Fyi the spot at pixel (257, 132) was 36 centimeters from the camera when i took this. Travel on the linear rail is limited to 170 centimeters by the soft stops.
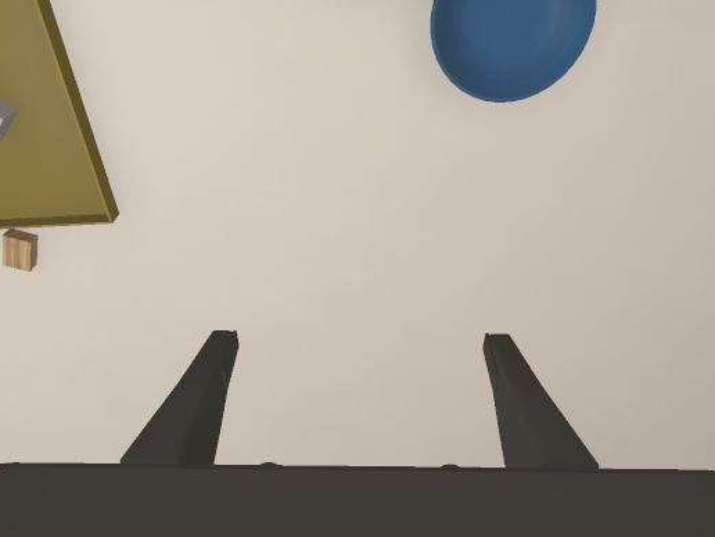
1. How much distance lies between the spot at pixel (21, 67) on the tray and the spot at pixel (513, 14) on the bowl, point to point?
I get 30 centimeters.
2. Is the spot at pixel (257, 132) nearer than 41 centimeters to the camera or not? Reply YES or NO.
YES
